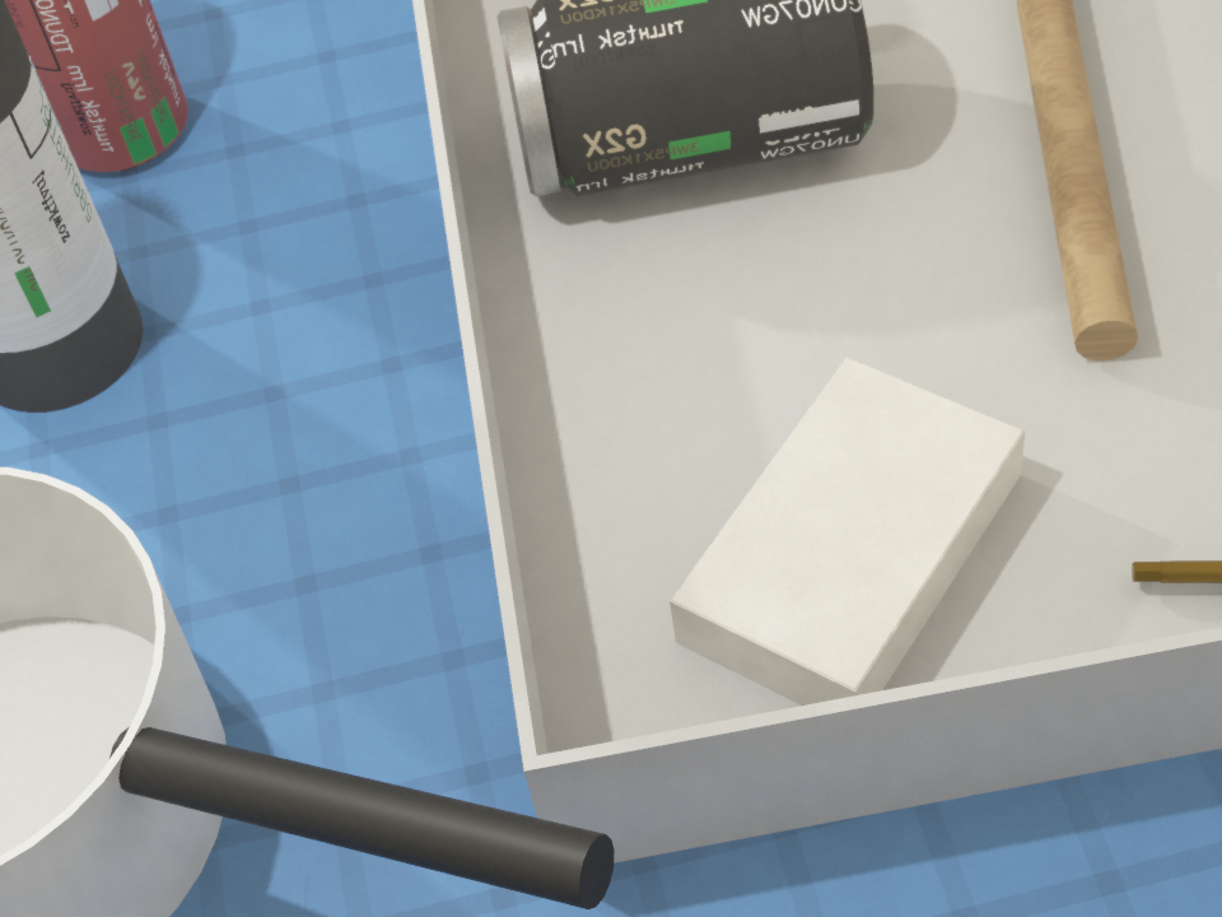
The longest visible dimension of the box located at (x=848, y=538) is 13.3 cm.
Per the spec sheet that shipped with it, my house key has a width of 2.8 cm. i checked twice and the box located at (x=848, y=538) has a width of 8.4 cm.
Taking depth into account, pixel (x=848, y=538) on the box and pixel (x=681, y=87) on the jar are 22.2 cm apart.
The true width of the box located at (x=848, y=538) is 8.4 cm.
